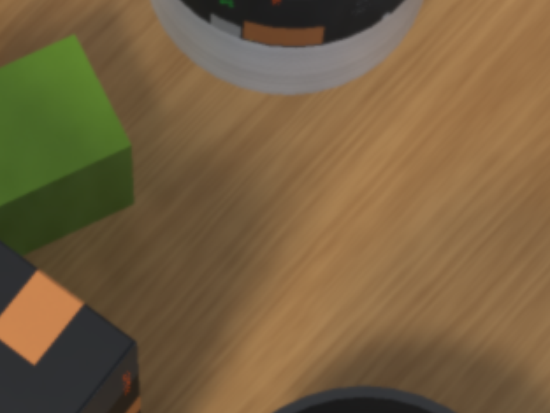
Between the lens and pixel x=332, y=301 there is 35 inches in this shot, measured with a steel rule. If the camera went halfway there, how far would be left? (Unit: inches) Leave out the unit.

17.5

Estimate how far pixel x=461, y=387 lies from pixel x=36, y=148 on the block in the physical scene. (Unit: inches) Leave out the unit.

6.3

